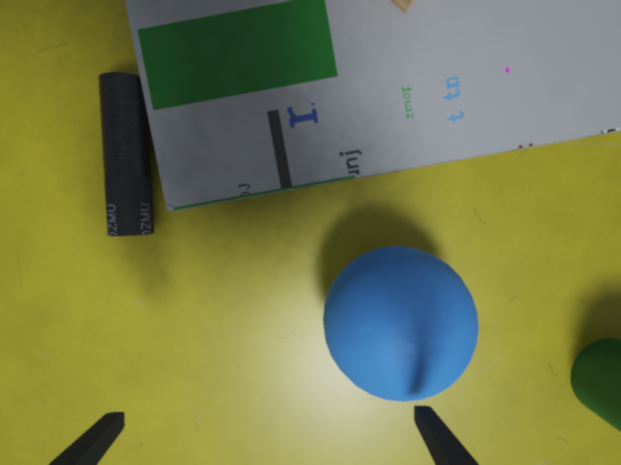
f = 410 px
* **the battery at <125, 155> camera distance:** 163 mm
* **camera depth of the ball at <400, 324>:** 127 mm
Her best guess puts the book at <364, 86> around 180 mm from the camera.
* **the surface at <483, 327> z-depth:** 184 mm
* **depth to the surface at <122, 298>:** 184 mm
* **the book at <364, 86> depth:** 164 mm
